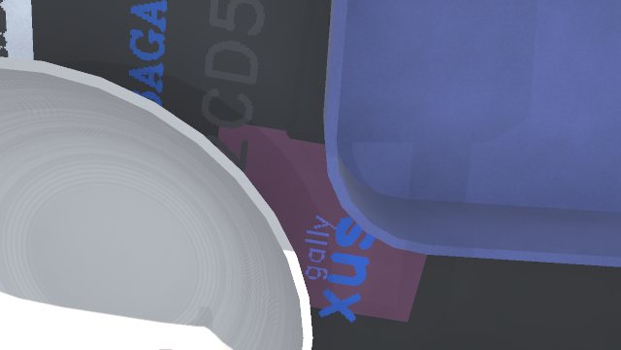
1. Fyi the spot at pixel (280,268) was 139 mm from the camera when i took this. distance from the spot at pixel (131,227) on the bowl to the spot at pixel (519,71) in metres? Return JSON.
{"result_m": 0.163}
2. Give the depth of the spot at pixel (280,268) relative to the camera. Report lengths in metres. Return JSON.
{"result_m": 0.139}
